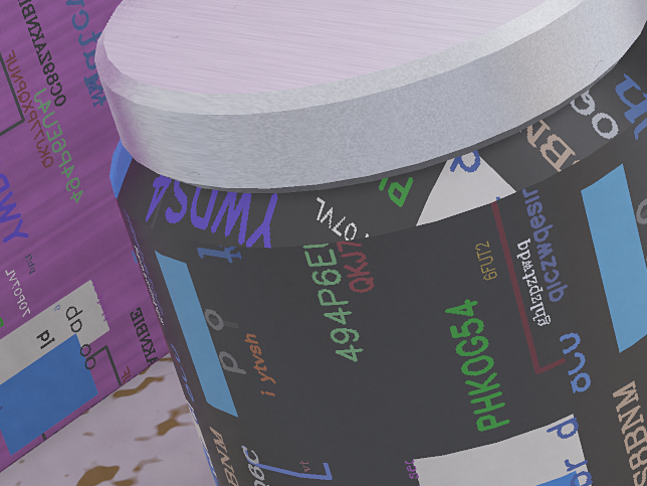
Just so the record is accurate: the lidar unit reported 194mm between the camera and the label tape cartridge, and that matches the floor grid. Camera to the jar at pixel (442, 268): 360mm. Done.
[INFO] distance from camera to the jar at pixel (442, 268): 360mm
